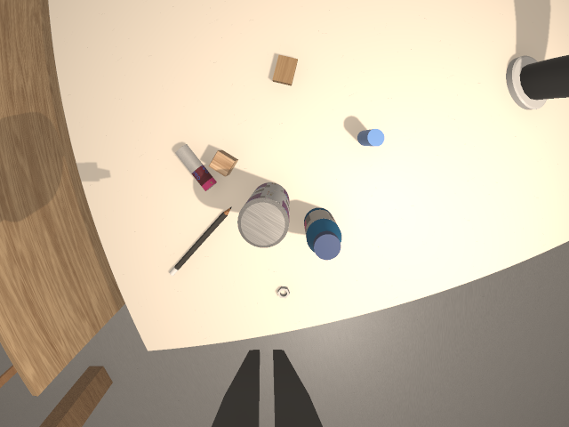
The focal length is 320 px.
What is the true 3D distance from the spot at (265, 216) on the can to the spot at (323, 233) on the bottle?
I'd say 7.2 cm.
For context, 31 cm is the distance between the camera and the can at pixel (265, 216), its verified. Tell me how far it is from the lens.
The camera is 31 cm from the can at pixel (265, 216).
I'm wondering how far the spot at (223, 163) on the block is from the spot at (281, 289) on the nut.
20 cm
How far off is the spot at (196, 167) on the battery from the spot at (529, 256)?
I get 57.6 cm.
